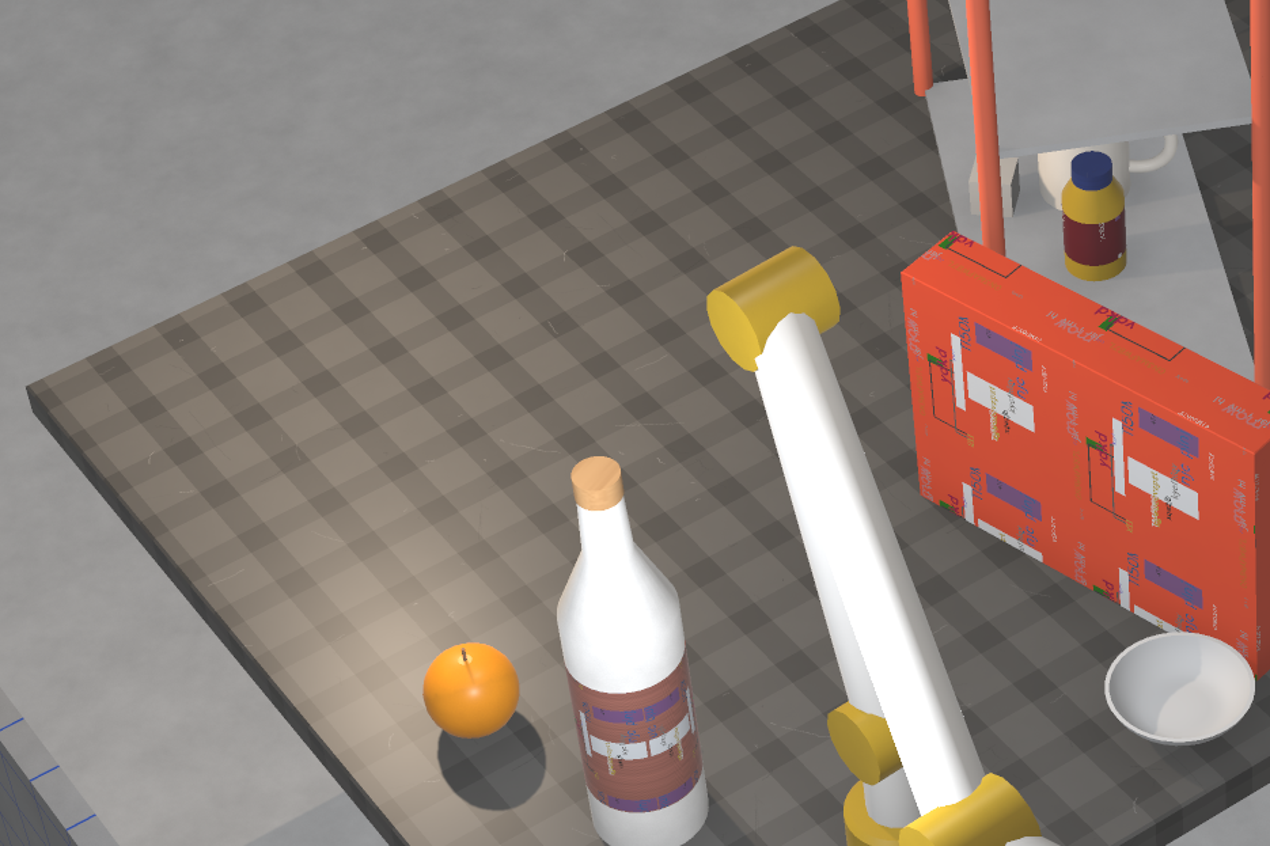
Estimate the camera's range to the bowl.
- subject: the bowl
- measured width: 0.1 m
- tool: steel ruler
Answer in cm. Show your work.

Actual size ≈ 10.0 cm (given)
Endpoints: (1104, 688), (1254, 688)
Apparent size = 1254 - 1104 = 150 px
Focal length ≈ 3990 px
Depth = focal length * actual size / apparent size = 3990 * 10.0 / 150 = 266.0 cm
